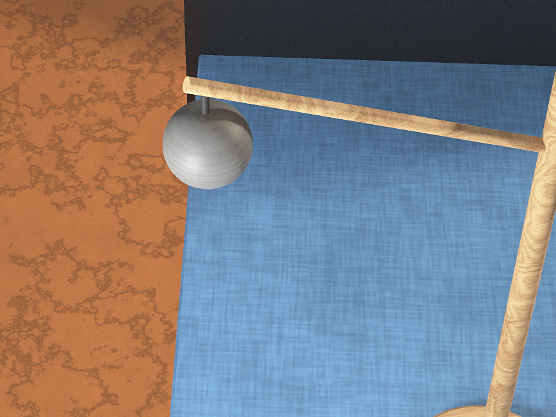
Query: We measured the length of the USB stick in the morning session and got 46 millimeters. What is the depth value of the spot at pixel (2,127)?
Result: Approx. 2368 millimeters.
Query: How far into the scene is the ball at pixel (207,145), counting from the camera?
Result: Approx. 704 millimeters.
